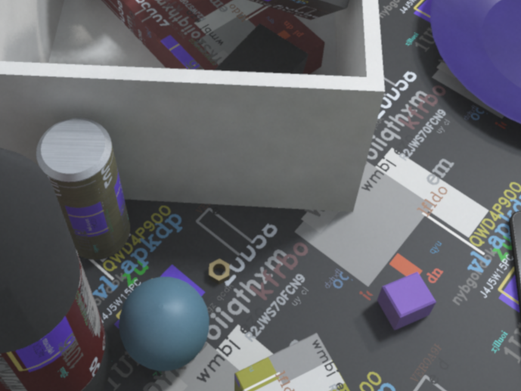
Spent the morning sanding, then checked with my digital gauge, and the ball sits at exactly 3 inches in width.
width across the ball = 3 inches.
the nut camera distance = 29.2 inches.
